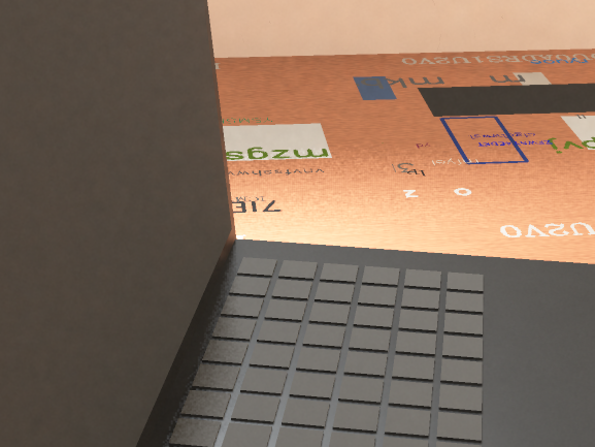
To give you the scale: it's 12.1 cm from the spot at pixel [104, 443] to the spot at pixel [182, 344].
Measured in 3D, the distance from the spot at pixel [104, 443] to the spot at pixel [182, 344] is 12.1 cm.
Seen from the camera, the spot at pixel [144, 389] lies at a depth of 51.7 cm.
